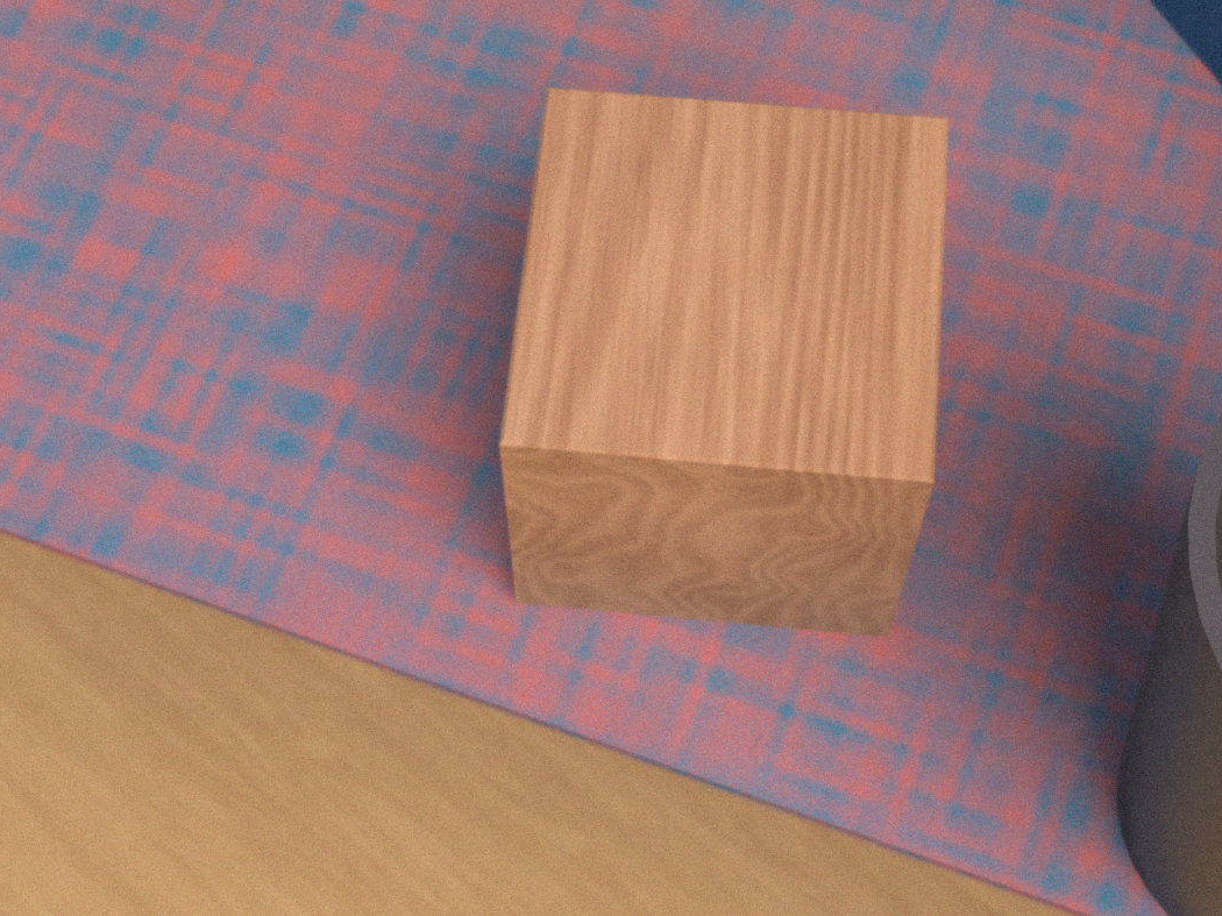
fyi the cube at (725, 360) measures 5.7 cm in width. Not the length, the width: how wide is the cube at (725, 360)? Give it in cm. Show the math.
Actual span ≈ 5.7 cm (given)
So the width is 5.7 cm.
